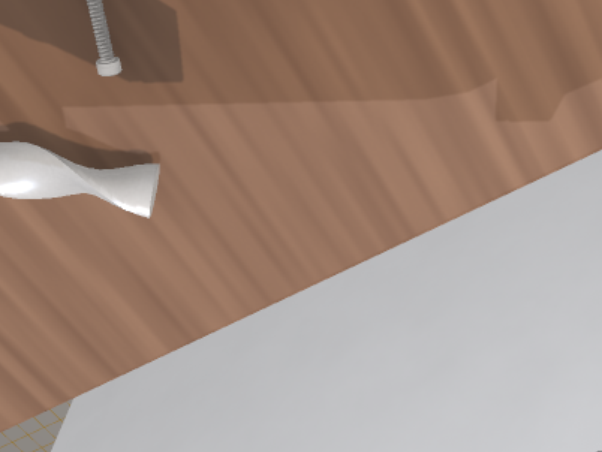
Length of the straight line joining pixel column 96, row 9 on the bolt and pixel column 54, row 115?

A string stretched from pixel column 96, row 9 on the bolt to pixel column 54, row 115 would measure 0.027 m.

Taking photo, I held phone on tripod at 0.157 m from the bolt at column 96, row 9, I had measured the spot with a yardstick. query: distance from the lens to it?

The distance from the camera to the bolt at column 96, row 9 is 0.157 m.

